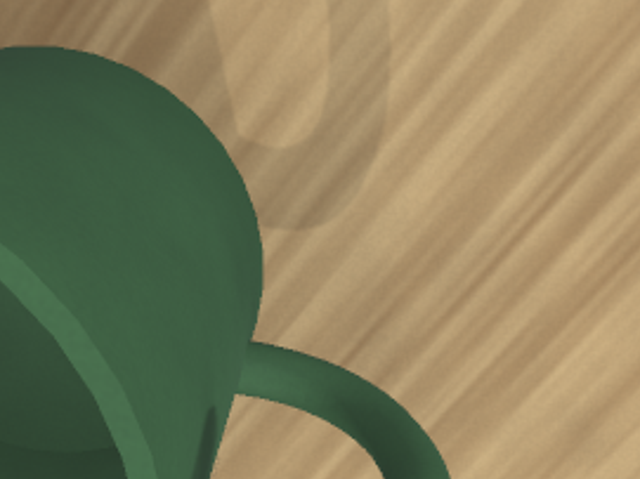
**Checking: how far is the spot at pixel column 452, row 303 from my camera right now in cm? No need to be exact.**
roughly 20 centimetres

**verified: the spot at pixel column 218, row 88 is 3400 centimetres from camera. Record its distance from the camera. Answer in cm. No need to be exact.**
Roughly 19 centimetres. The 3400 centimetres figure must have the wrong number or unit.

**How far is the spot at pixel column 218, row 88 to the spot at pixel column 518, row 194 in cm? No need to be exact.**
roughly 6 centimetres

